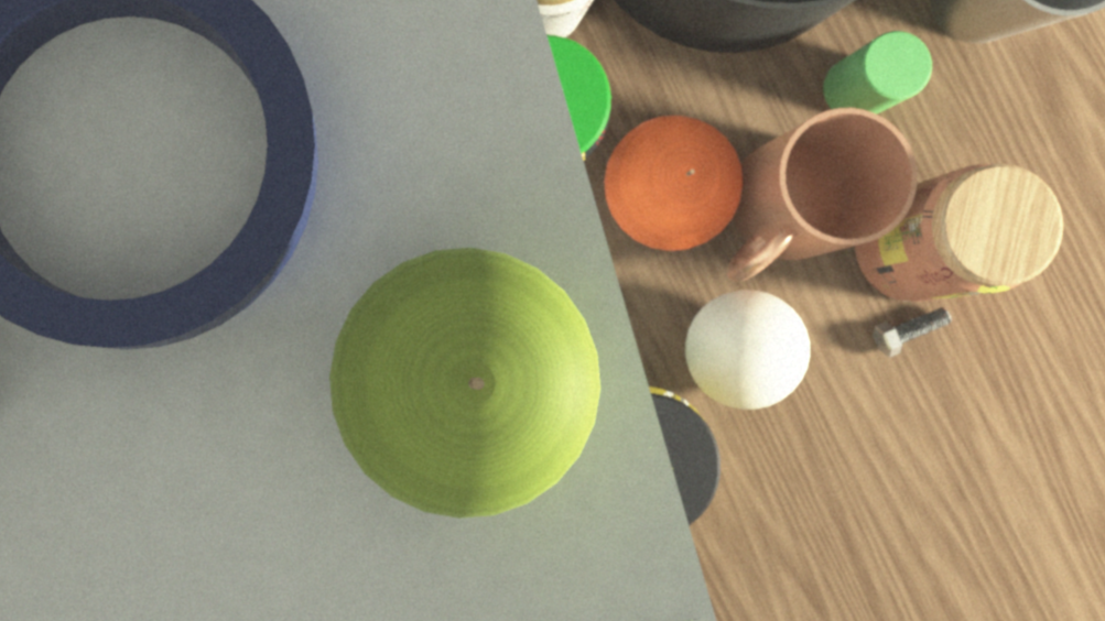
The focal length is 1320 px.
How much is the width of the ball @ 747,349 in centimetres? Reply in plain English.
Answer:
Measured across, the ball @ 747,349 comes to 7 cm.
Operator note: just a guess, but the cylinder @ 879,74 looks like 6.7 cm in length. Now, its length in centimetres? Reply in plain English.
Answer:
The true length of the cylinder @ 879,74, not its pixel size, is 6.8 cm.
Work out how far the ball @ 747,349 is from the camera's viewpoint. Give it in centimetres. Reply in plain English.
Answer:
The ball @ 747,349 has a depth from the camera of 77 cm.
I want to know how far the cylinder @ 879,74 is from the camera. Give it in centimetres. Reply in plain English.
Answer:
Measured from the camera, the cylinder @ 879,74 is 77.9 cm away.
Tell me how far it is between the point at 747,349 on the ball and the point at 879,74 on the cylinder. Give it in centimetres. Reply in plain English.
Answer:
A string stretched from the point at 747,349 on the ball to the point at 879,74 on the cylinder would measure 18.1 cm.
